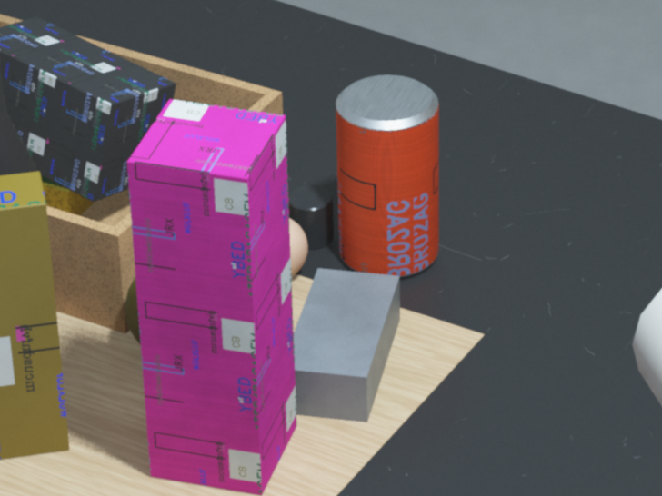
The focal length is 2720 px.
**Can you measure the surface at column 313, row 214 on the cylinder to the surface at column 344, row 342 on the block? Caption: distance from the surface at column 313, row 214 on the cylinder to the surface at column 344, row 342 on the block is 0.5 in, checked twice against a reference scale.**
It looks closer to 0.5 ft, so I'd double-check that 0.5 in.

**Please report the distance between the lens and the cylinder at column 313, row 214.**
Approximately 5.9 ft

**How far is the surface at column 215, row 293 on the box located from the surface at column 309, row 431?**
Approximately 0.5 ft

